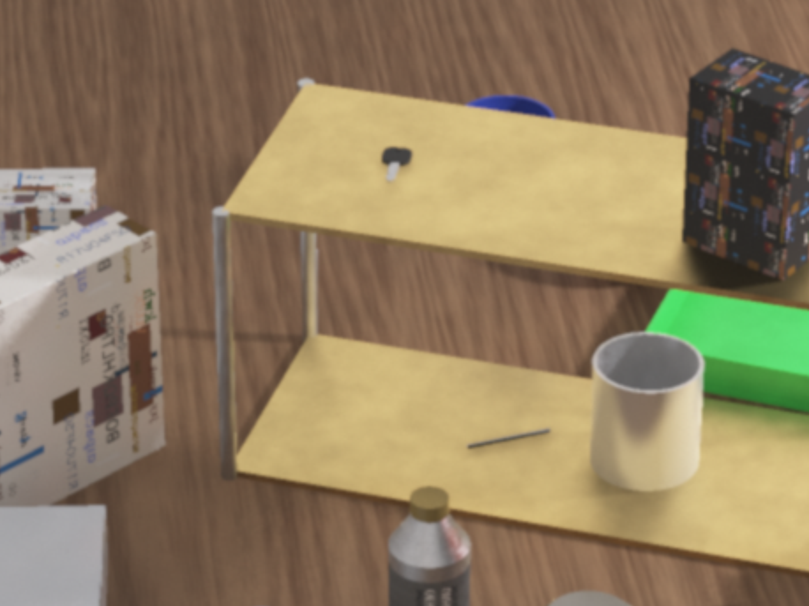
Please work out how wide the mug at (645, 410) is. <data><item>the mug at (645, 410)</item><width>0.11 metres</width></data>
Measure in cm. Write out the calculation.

True size = 11.0 cm (from the question)
So the width is 11.0 cm.
